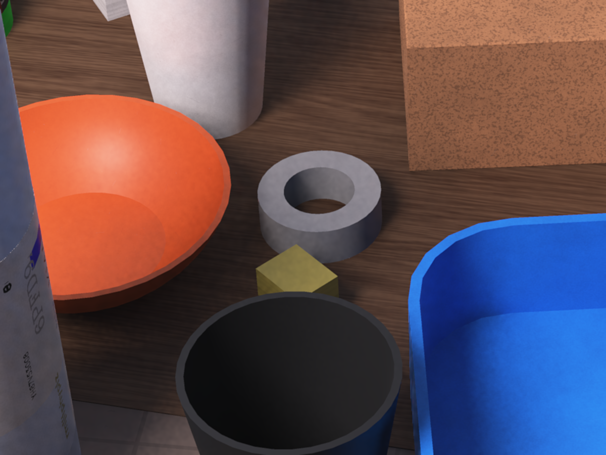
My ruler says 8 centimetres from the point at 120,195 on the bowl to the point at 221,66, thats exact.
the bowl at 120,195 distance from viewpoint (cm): 102
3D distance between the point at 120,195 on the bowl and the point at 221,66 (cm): 8
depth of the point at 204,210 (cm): 98
